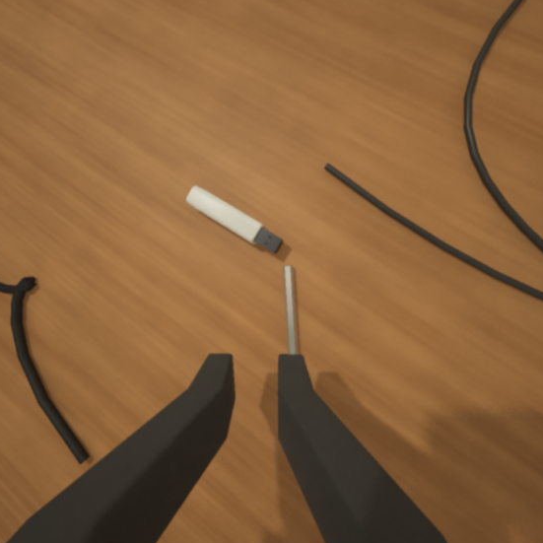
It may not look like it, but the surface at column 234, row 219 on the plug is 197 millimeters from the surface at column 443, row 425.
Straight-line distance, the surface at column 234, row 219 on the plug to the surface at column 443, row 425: 197 millimeters.
